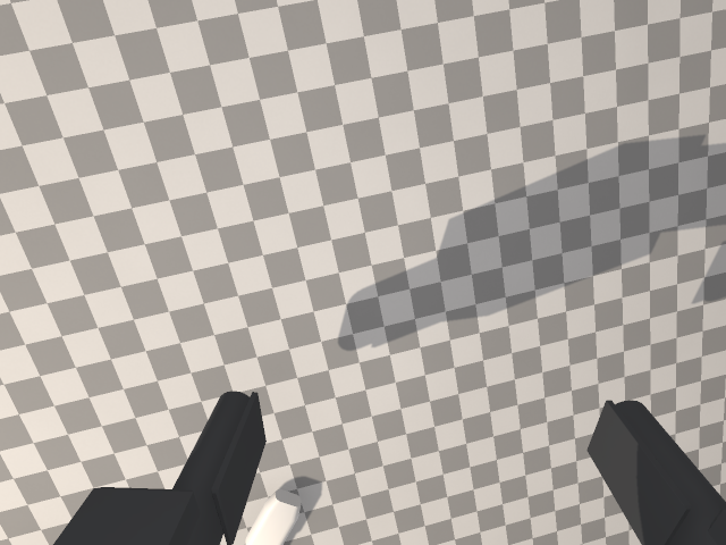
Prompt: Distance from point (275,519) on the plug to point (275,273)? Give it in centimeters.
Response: approx. 9.6 cm

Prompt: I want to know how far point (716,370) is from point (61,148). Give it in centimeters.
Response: approx. 26.4 cm

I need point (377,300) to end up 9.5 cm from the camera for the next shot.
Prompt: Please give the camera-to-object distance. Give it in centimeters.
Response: approx. 13.5 cm

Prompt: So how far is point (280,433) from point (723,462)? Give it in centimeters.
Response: approx. 20.6 cm

